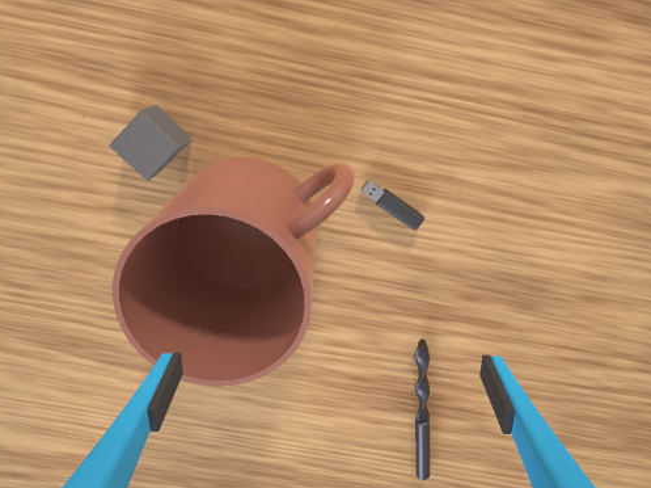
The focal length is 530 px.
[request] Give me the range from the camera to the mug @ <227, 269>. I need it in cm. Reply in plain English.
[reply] Roughly 34.3 cm from the viewpoint.
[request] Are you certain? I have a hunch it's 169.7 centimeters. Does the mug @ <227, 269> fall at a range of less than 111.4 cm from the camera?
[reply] yes
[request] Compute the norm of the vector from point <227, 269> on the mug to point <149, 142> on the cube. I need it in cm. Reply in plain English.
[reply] Just about 9.6 cm.
